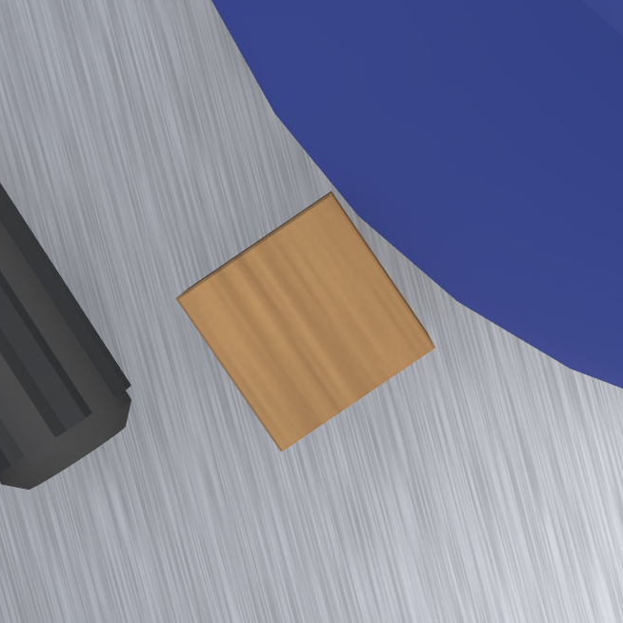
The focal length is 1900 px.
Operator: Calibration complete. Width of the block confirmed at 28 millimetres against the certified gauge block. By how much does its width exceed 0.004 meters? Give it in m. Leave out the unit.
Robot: 0.024
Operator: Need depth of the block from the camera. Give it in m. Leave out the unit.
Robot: 0.282
